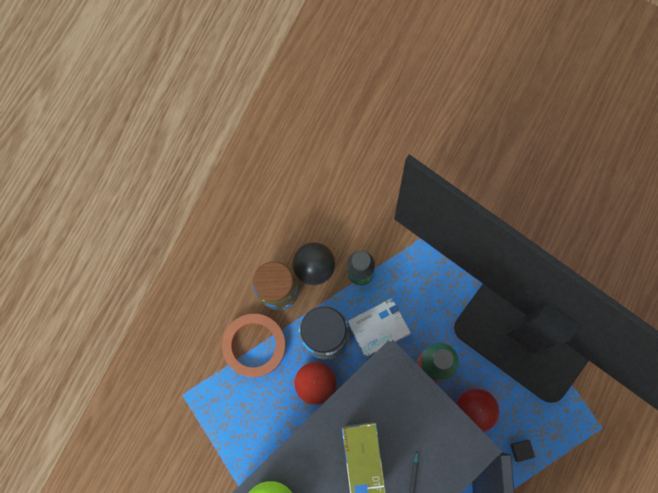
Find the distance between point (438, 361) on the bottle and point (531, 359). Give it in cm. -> About 24.7 cm.
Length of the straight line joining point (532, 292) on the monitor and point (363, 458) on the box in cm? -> Estimated: 40.7 cm.
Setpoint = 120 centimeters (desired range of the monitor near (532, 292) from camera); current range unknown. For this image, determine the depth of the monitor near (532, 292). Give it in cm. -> Depth: 130.7 cm.
